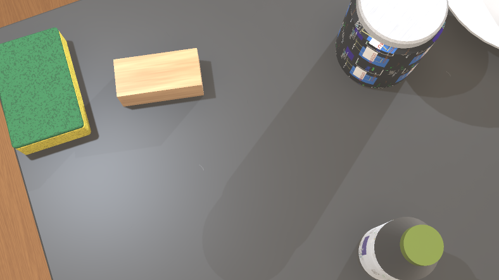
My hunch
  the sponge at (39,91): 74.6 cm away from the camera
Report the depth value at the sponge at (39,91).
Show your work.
Real size ~ 7.5 cm
Endpoints: (1, 101), (76, 81)
Size in the image = sqrt((76 - 1)**2 + (101 - 81)**2) = 78 px
Focal length ~ 700 px
Depth = focal length * real size / size in the image = 700 * 7.5 / 78 = 67.3 cm
